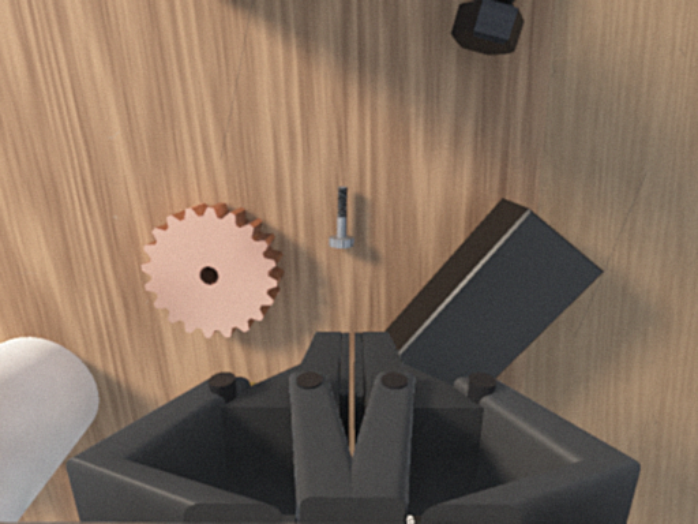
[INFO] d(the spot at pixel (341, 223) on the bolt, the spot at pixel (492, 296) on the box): 2.3 in
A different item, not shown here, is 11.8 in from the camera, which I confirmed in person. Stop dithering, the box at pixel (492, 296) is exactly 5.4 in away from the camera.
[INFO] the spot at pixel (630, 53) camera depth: 5.6 in
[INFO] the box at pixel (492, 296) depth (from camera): 5.4 in
